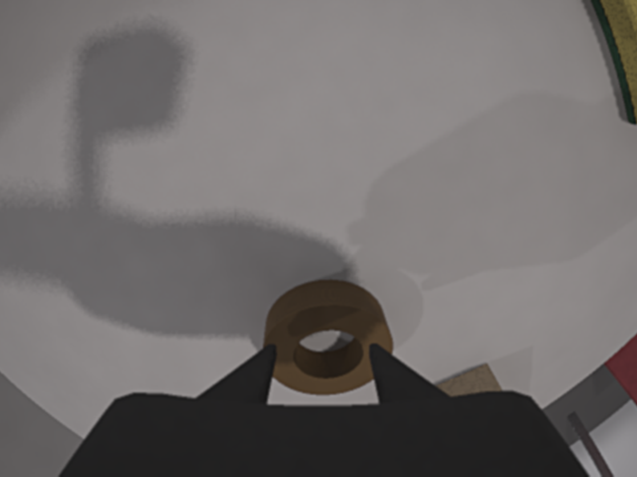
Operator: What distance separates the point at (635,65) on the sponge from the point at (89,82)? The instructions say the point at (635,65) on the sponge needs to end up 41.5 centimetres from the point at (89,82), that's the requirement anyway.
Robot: Somewhere around 24.6 centimetres.
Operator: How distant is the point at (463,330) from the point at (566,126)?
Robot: Around 12.1 centimetres, point to point.
